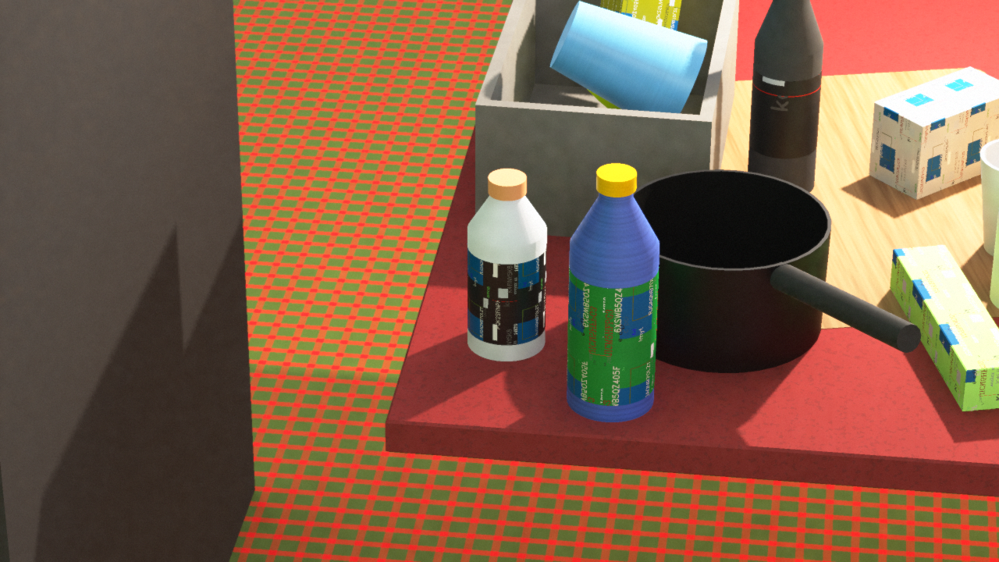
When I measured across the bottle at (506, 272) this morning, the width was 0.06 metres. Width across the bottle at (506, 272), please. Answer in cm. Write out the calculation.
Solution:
True size = 6.0 cm, as given
There's nothing to calculate: the width is 6.0 cm.
